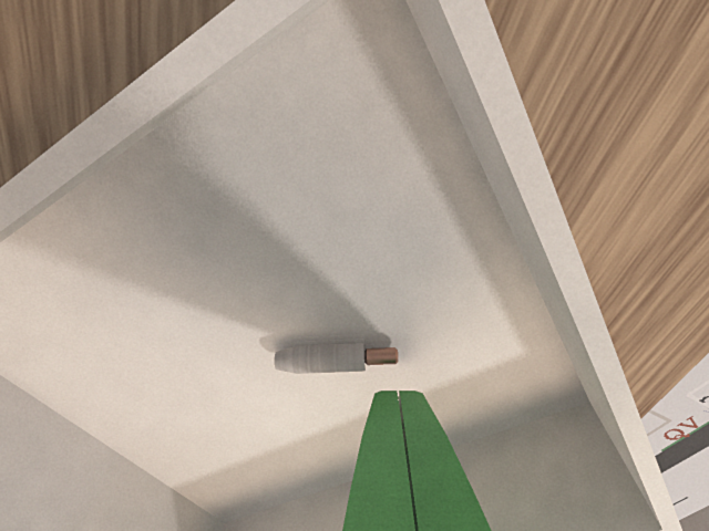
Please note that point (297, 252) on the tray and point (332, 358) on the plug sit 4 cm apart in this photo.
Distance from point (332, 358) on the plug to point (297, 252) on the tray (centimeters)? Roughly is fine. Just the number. 4
